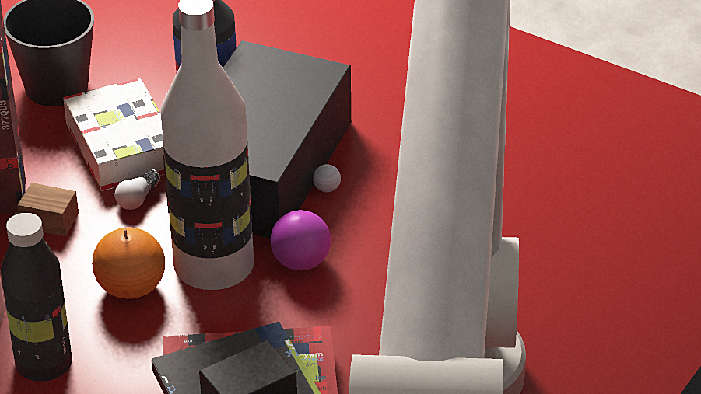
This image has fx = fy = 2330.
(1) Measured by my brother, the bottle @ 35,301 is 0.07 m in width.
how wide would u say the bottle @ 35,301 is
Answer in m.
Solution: 0.07 m.
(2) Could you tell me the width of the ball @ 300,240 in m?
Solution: About 0.08 m.
